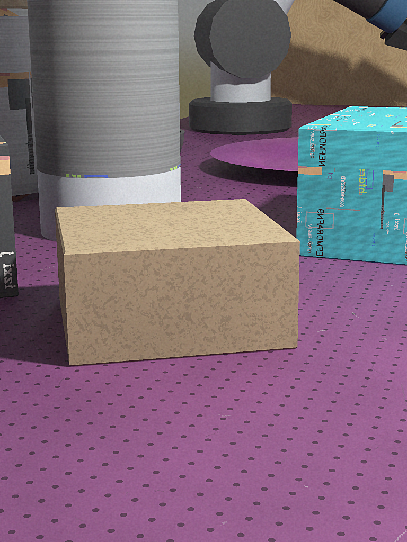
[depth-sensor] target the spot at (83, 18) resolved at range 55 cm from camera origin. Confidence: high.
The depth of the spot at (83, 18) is 55 cm.
